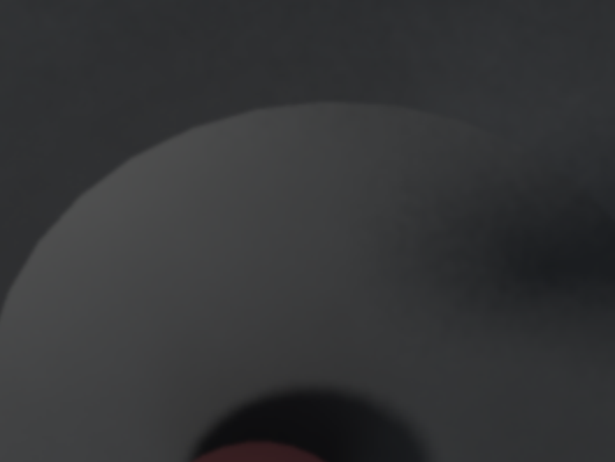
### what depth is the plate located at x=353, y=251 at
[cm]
Its depth is about 20.6 cm.

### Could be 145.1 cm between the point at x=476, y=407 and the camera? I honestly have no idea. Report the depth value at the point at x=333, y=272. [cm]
I'd say 20.7 cm.

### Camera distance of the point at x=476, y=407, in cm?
Roughly 21.8 cm from the viewpoint.

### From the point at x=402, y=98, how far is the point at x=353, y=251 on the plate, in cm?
Looks like 2.8 cm.

